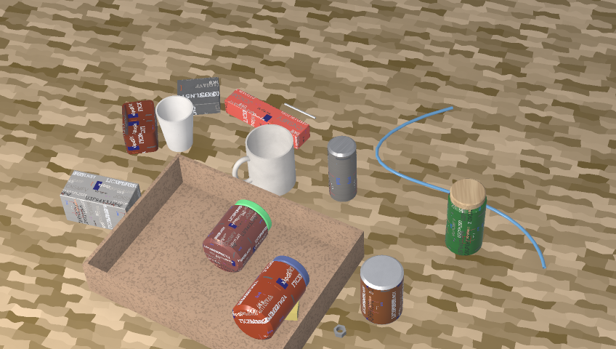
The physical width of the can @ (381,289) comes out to 0.2 feet.
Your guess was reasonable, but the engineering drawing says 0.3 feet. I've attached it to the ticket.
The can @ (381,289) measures 0.3 feet across.
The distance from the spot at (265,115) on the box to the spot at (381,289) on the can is 2.2 feet.
